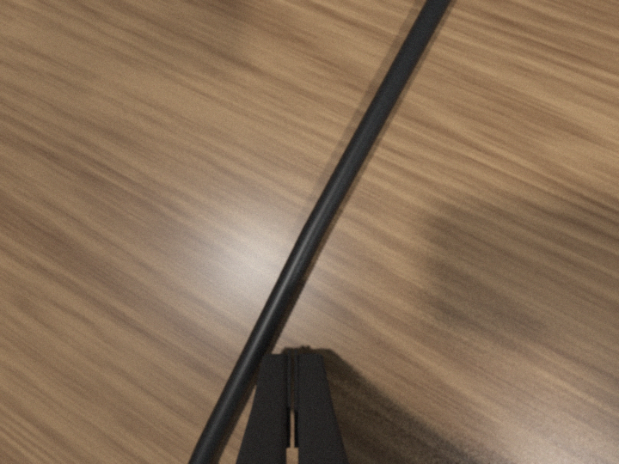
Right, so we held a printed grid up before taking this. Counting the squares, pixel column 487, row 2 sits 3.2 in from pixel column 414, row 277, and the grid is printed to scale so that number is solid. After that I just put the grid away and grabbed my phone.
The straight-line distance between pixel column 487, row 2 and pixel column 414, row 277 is 3.2 in.
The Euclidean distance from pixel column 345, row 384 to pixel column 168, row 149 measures 3.5 in.
